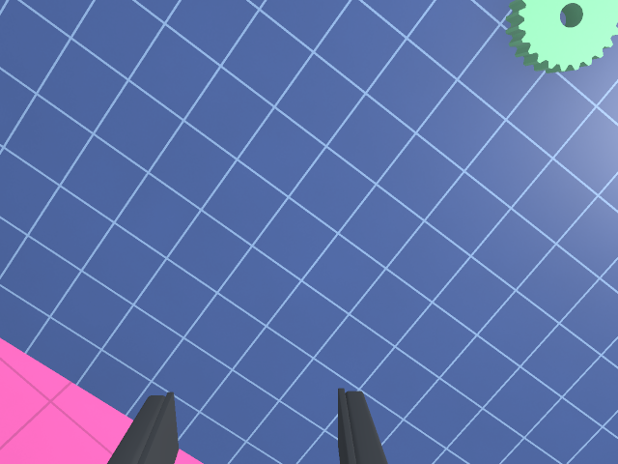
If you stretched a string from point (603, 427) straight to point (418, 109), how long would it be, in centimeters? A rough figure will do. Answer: Around 16 cm
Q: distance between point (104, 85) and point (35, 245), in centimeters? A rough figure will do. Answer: Around 7 cm
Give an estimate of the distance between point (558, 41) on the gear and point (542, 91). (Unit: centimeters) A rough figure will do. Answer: Around 2 cm
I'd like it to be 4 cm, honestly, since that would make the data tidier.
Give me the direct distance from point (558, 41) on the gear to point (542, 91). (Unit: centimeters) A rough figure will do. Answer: Around 2 cm
